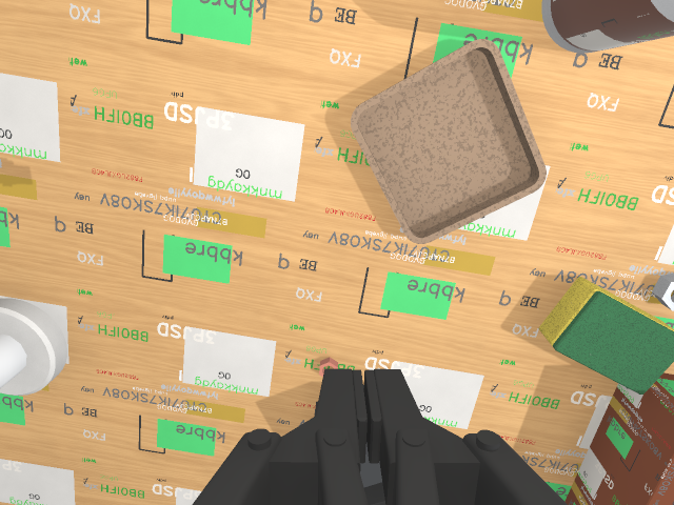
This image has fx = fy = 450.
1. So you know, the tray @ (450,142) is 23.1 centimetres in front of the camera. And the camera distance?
According to the information above, 23.1 centimetres.
